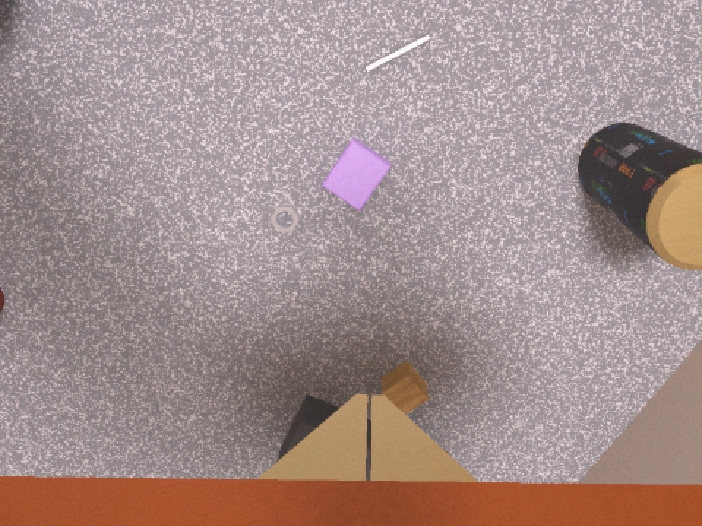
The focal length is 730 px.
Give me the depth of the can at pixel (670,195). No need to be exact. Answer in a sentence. The can at pixel (670,195) has a depth from the camera of 33cm.
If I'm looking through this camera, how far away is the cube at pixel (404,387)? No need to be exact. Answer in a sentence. The distance between the lens and the cube at pixel (404,387) is 49cm.
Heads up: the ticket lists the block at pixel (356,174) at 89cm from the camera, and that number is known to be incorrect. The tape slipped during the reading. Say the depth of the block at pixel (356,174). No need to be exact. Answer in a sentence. Seen from the camera, the block at pixel (356,174) lies at a depth of 45cm.
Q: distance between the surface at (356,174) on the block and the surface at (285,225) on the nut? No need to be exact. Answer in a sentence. From the surface at (356,174) on the block to the surface at (285,225) on the nut it is 6cm.
